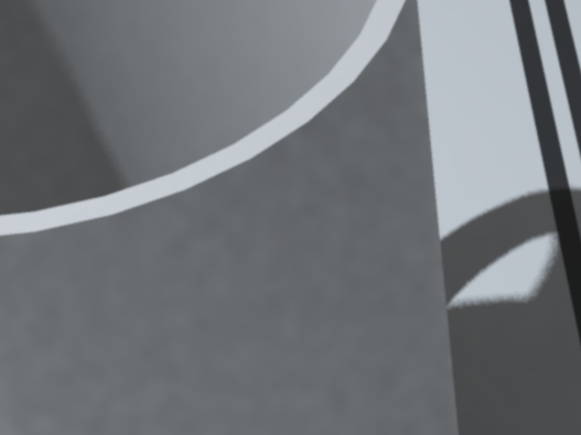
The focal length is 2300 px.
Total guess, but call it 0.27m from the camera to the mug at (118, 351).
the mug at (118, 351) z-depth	0.23m
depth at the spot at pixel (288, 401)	0.25m
